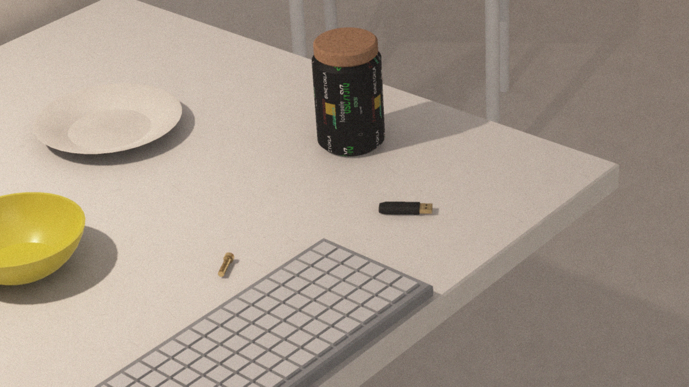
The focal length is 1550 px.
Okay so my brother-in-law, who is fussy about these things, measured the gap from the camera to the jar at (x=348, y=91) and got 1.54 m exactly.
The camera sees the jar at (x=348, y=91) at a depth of 1.54 m.
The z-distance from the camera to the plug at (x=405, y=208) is 1.48 m.
